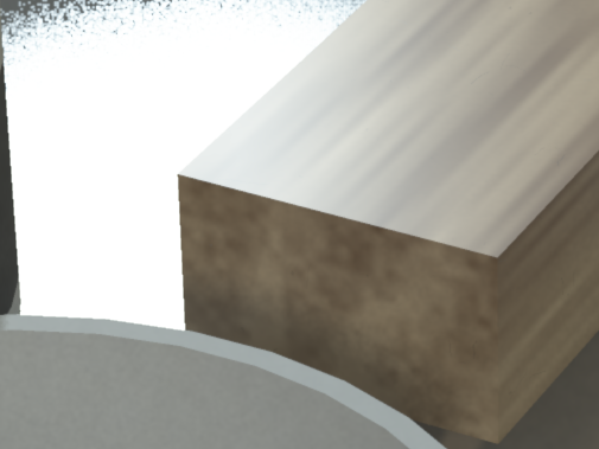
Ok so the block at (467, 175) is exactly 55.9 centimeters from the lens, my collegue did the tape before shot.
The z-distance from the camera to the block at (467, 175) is 55.9 centimeters.
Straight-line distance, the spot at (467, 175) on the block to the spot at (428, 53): 3.3 centimeters.
